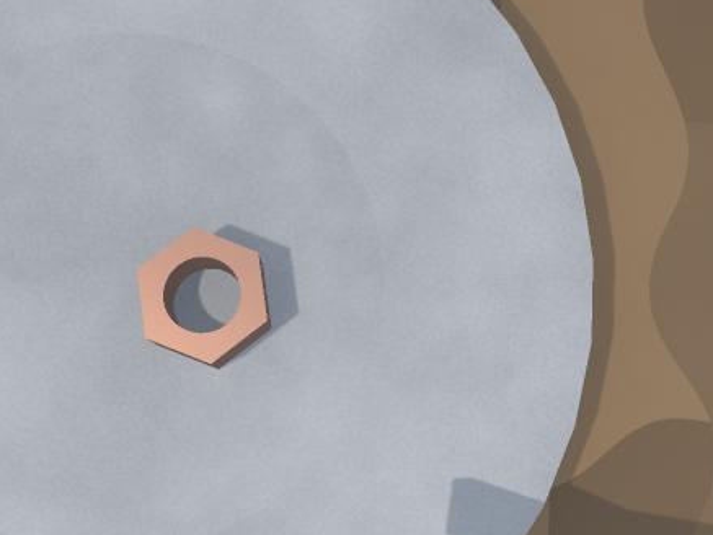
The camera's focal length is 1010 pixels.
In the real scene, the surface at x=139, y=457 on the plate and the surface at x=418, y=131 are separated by 9.5 cm, point to point.
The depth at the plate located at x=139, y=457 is 22 cm.
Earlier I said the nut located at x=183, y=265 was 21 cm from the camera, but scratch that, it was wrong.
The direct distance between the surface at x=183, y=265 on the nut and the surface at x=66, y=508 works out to 5.9 cm.
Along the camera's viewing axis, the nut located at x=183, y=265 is 21.7 cm out.
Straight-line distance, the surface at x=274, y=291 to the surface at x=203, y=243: 2.1 cm.
